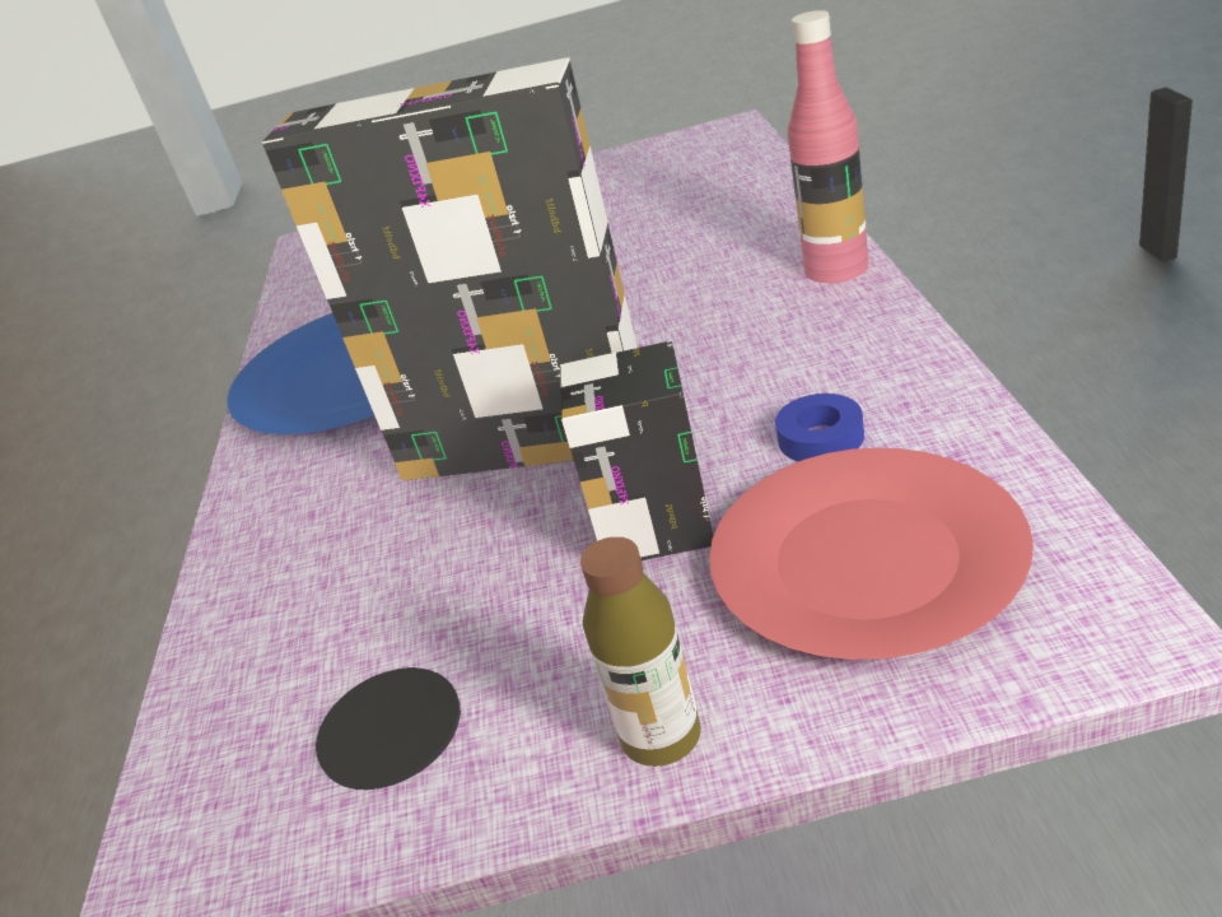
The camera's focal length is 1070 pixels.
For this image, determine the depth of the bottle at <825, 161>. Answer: roughly 92.5 cm
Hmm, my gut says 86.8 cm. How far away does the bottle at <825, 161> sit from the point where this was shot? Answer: roughly 92.5 cm
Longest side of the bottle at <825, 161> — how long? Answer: roughly 23.4 cm
